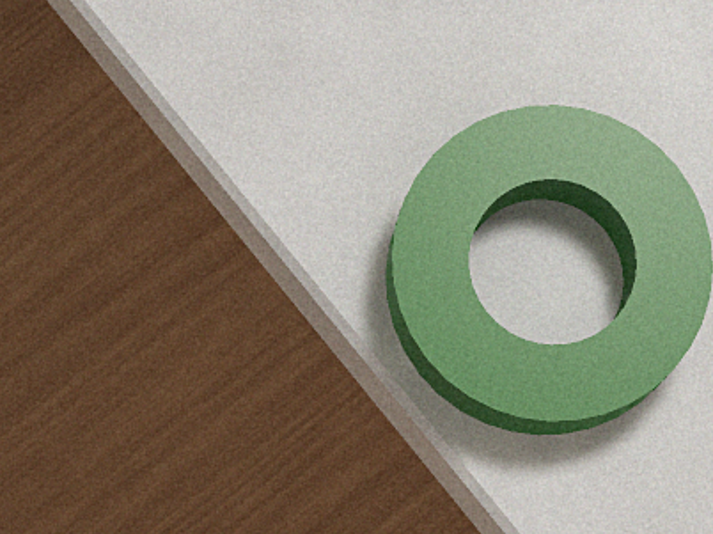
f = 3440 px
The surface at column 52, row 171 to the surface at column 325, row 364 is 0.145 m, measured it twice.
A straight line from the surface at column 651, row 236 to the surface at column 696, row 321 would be 0.018 m long.
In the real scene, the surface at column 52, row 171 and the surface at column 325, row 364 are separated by 0.145 m, point to point.
